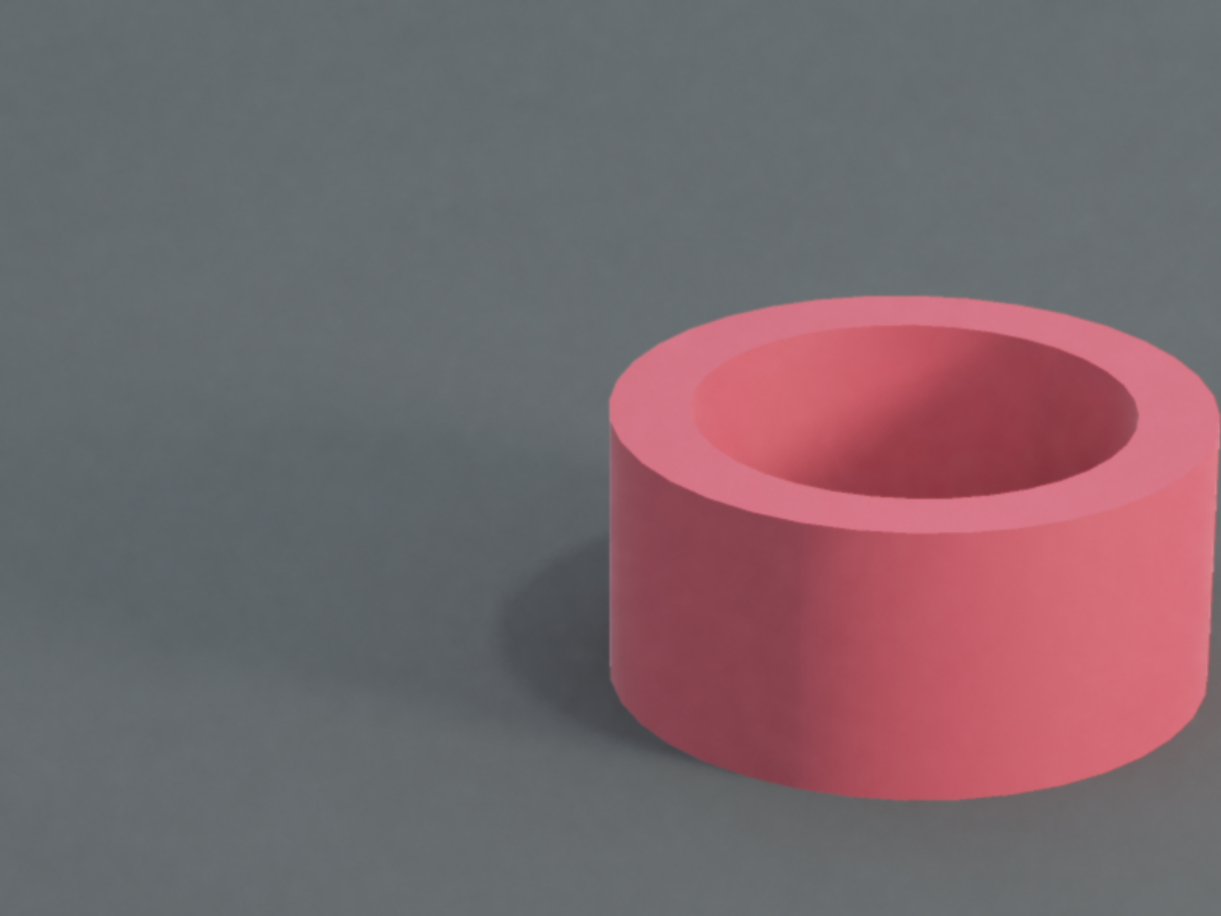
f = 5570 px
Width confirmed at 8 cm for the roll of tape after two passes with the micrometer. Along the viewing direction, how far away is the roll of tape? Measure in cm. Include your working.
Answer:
True span = 8.0 cm (given)
Endpoints: (610, 548), (1212, 548)
Span in pixels = 1212 - 610 = 602 px
Depth = focal length × true span / span in pixels = 5570 × 8.0 / 602 = 74.0 cm
